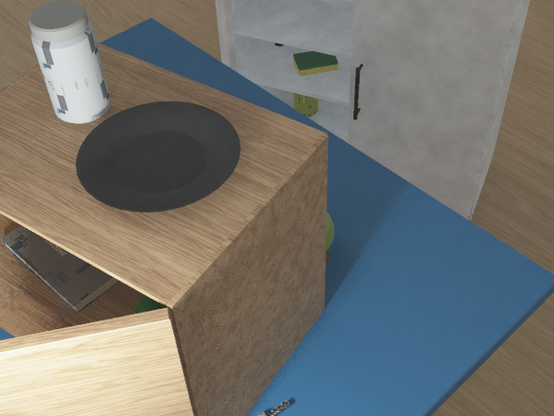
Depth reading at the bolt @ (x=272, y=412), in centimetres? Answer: 89.2
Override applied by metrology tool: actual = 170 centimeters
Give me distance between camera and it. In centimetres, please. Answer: 170
